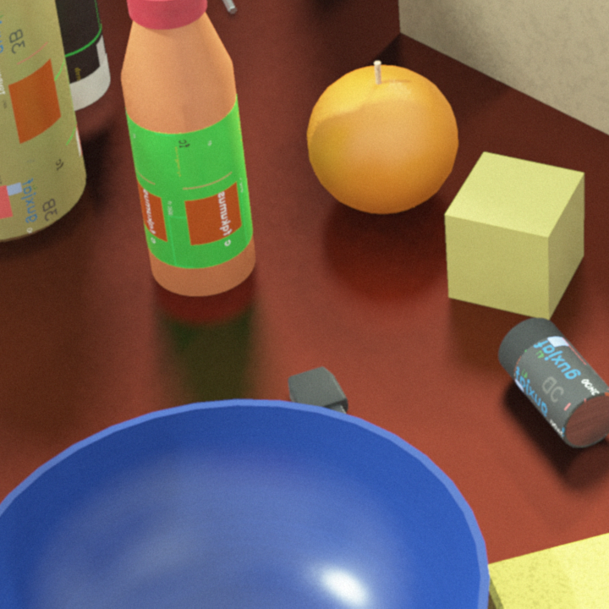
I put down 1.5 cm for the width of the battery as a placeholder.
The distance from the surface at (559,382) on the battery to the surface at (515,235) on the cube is 7.2 cm.
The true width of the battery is 2.5 cm.
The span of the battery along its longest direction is 5.6 cm.
